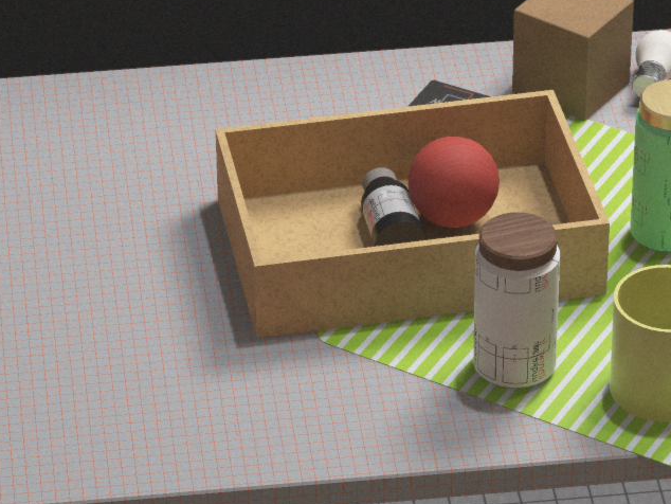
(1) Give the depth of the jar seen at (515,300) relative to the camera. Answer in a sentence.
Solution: It's 2.9 m away.
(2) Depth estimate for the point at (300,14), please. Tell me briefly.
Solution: Around 3.55 m.
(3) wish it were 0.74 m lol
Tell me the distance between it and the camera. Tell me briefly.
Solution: About 3.55 m from the camera.
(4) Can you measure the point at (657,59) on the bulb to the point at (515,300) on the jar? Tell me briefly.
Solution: About 0.46 m, straight-line.
